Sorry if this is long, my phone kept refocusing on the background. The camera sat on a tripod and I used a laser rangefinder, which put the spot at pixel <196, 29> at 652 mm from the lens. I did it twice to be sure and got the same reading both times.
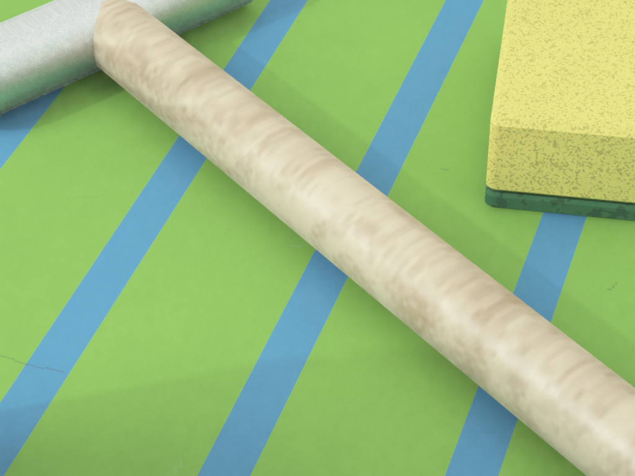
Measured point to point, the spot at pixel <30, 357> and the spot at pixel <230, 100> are 121 mm apart.
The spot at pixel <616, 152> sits 538 mm from the camera.
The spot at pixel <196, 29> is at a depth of 652 mm.
